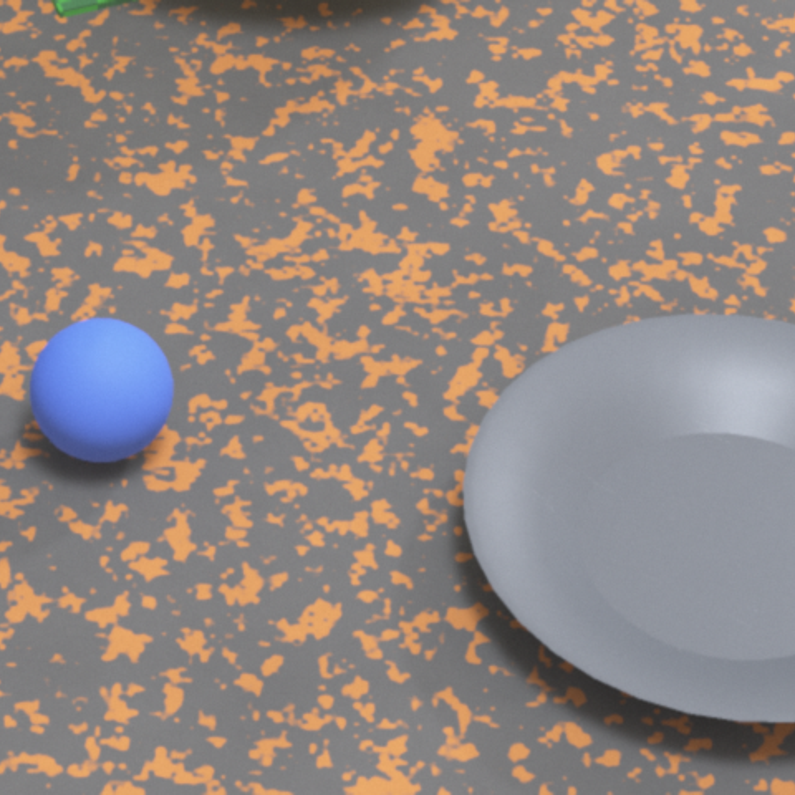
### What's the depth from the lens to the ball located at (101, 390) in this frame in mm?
roughly 856 mm

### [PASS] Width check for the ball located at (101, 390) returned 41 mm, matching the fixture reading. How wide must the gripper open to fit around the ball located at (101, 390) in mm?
41 mm

